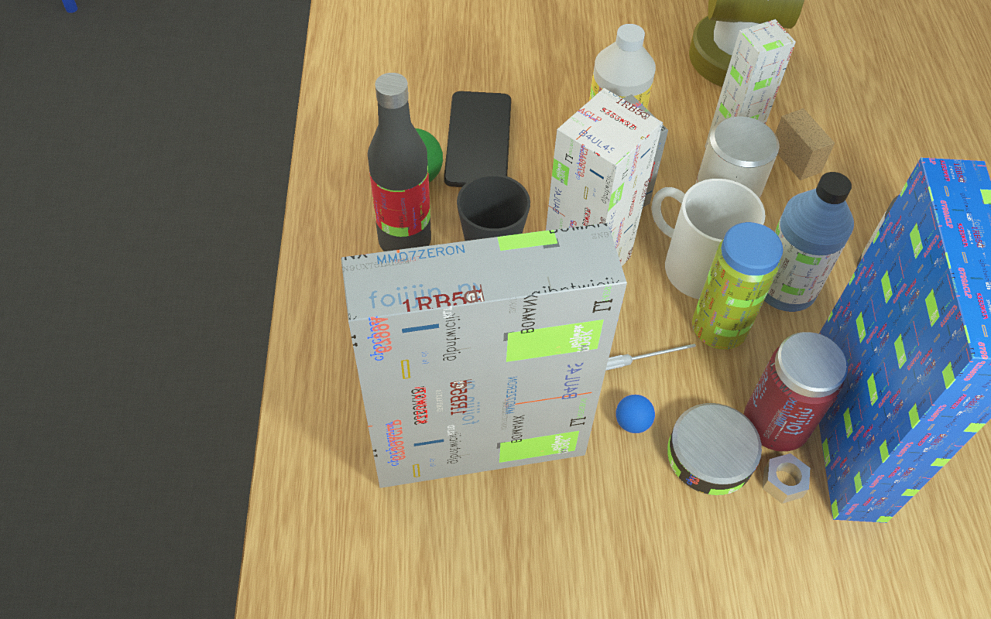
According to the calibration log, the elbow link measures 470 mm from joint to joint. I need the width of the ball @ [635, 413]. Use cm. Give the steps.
Distance: about 92.9 cm
Endpoints: (615, 413), (654, 413)
Apparent size = 654 - 615 = 39 px
Focal length: about 960 px
Physical size = distance * apparent size / focal length = 92.9 * 39 / 960 = 3.8 cm
